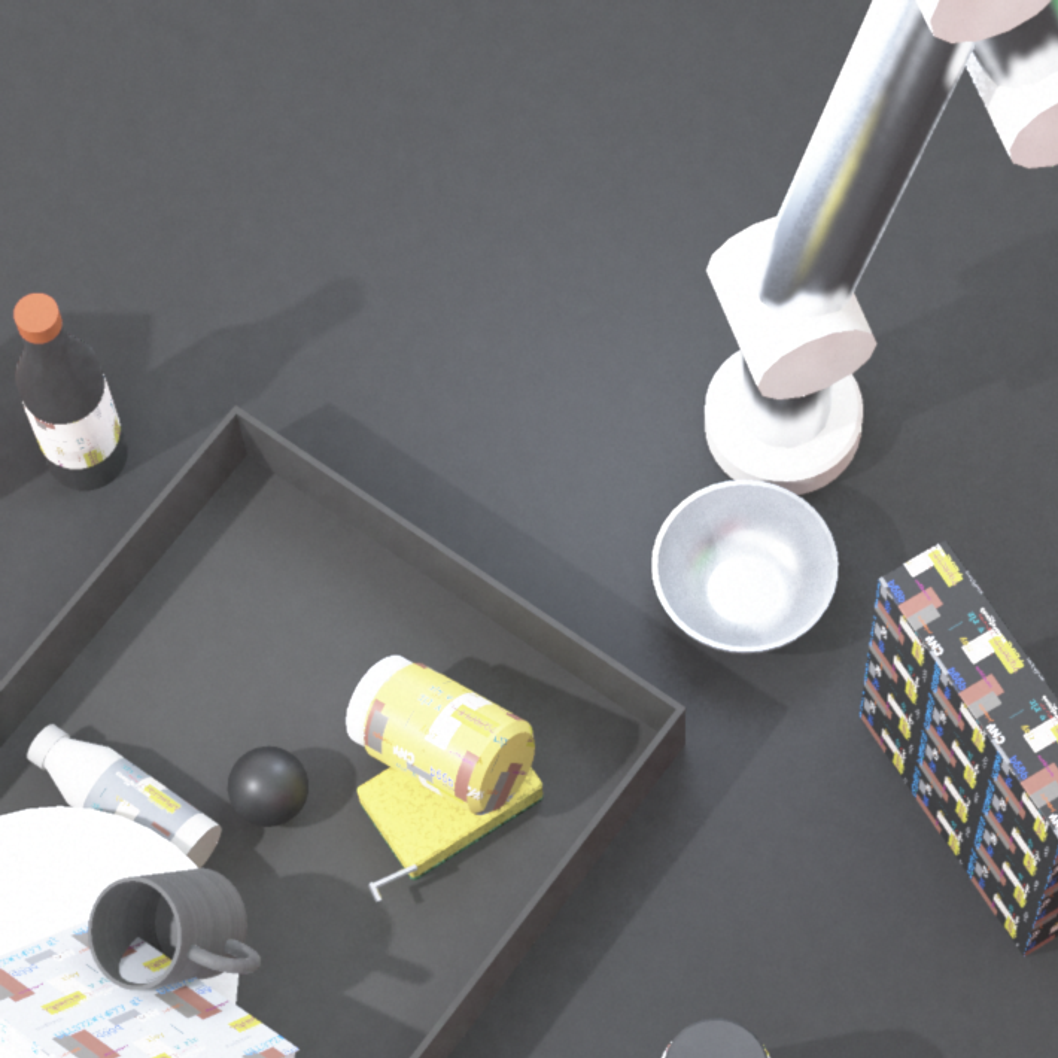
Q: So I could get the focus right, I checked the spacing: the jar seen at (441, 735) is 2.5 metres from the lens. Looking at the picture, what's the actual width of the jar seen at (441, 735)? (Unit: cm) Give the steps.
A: Depth = 250.0 cm (your figure)
Opposite edges: (414, 779), (465, 689)
Apparent size = √((465 − 414)² + (779 − 689)²) = 103 px
Focal length ≈ 3540 px
Actual size = depth × apparent size ÷ focal length = 250.0 × 103 ÷ 3540 = 7.3 cm
